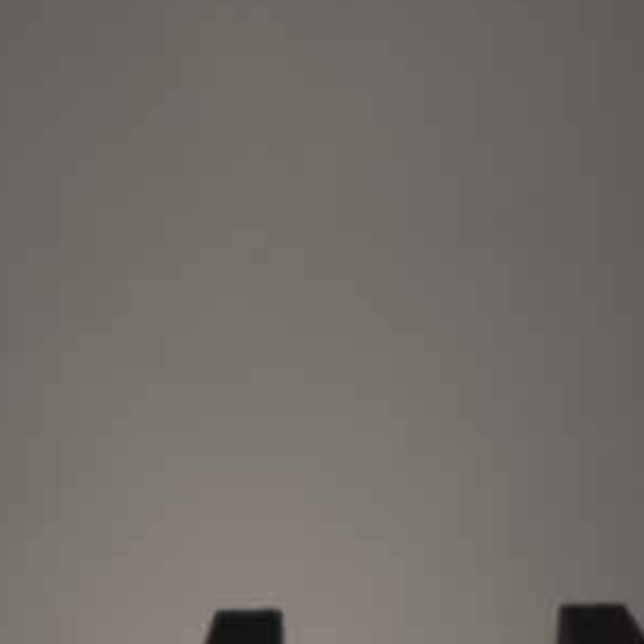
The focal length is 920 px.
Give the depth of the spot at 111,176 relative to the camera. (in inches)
Roughly 6.3 in.
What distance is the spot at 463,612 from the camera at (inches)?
Roughly 7.5 in.
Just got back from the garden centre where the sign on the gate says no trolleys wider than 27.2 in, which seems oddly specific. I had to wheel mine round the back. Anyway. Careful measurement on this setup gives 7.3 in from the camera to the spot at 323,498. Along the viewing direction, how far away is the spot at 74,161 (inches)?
Roughly 6.5 in.
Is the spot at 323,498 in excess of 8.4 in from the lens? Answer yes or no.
No.
